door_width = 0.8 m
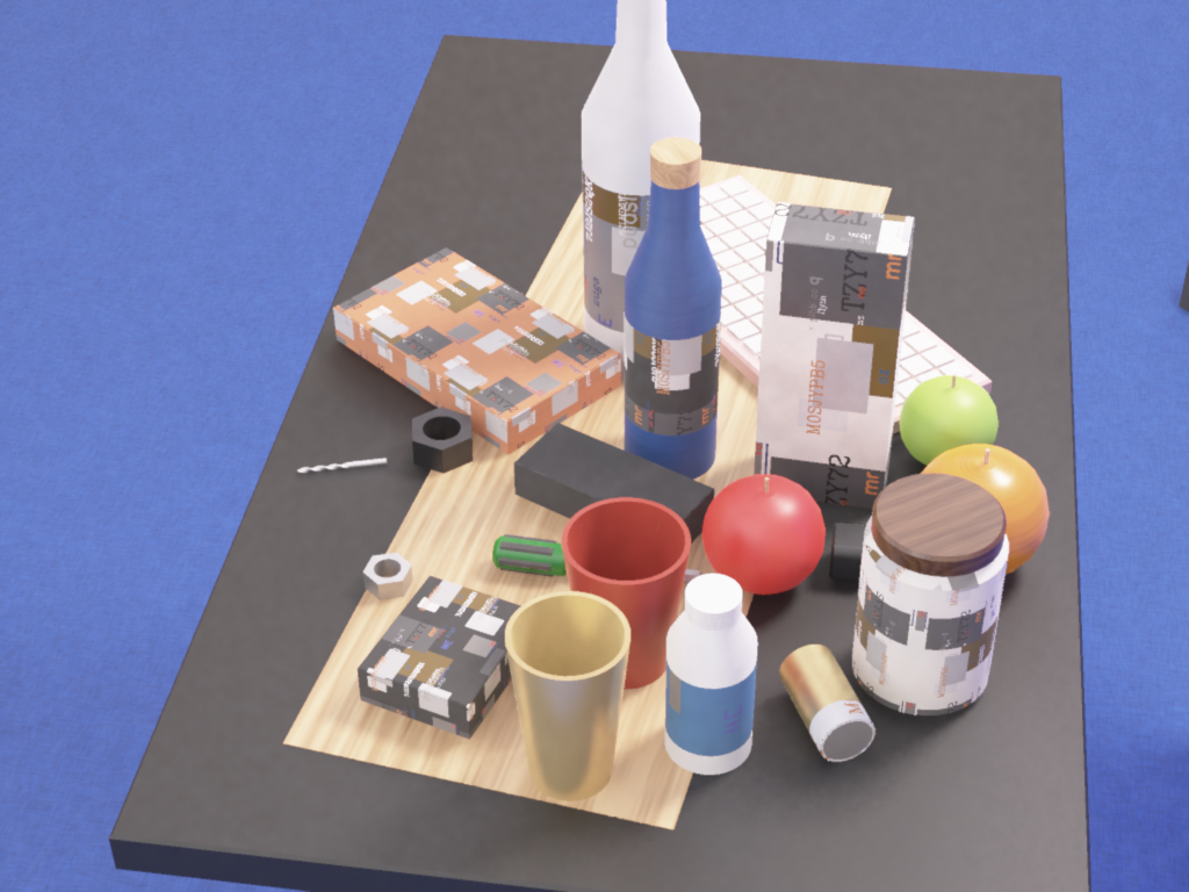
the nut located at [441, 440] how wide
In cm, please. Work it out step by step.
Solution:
Distance ≈ 137.0 cm
Opposite edges: (412, 440), (472, 440)
Span in the image = 472 − 412 = 60 px
Focal length ≈ 2120 px
Real span = distance × span in the image / focal length = 137.0 × 60 / 2120 = 3.9 cm
